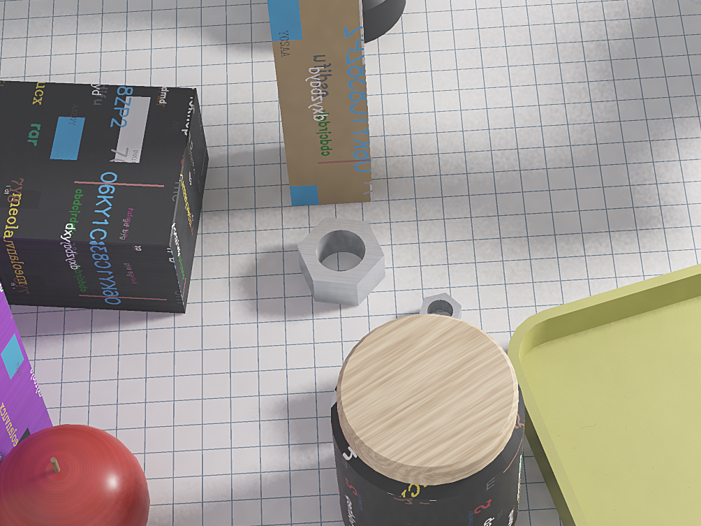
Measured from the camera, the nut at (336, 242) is 980 mm away.
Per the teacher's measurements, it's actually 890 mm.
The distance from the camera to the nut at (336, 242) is 890 mm.
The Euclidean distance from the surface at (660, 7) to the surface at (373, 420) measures 336 mm.
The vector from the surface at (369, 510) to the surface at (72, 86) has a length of 257 mm.
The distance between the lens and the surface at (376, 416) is 735 mm.
